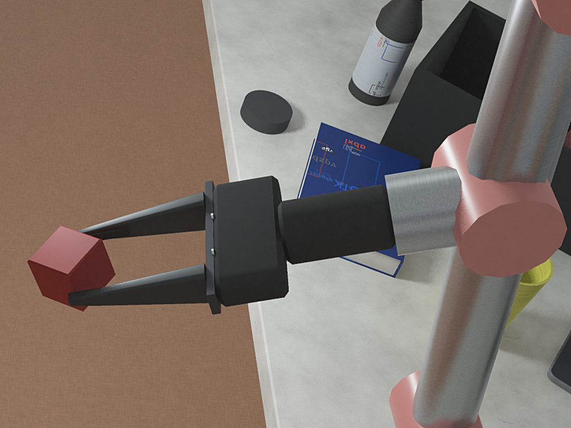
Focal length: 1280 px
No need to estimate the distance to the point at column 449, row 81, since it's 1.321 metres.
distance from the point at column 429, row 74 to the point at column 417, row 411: 0.408 metres
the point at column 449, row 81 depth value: 1.321 metres
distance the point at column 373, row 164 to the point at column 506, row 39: 0.541 metres
